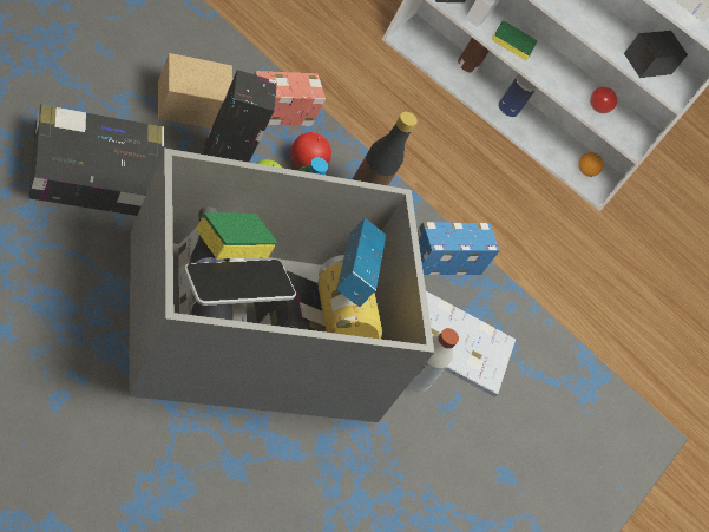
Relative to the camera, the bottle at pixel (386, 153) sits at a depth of 7.2 feet.
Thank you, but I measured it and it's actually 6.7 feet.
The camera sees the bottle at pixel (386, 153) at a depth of 6.7 feet.
